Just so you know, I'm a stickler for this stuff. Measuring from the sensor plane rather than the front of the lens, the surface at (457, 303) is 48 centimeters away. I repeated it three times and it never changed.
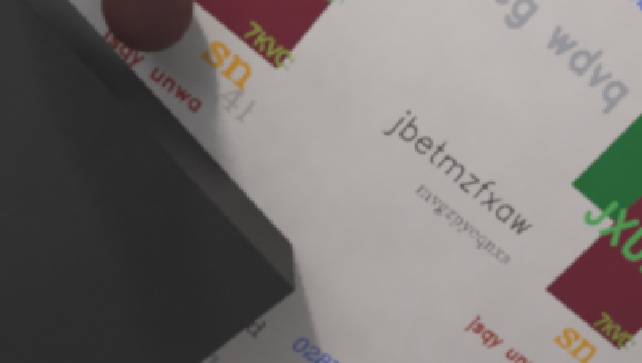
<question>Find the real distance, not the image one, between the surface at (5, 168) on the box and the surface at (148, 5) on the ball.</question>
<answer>9.5 centimeters</answer>
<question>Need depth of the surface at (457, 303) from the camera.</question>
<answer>48 centimeters</answer>
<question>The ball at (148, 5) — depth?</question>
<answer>38.1 centimeters</answer>
